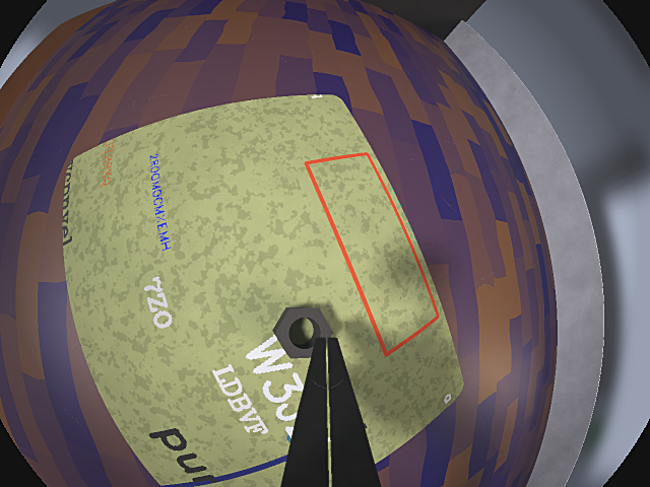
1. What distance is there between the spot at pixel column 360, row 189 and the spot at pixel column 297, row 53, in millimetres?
219mm.
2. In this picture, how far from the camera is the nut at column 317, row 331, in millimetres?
144mm.
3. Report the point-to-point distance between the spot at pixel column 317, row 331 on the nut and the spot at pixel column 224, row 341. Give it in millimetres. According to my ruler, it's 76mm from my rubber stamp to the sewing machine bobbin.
62mm.
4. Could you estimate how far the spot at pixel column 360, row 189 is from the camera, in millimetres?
196mm.
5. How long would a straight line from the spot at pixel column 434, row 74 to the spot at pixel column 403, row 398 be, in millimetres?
549mm.
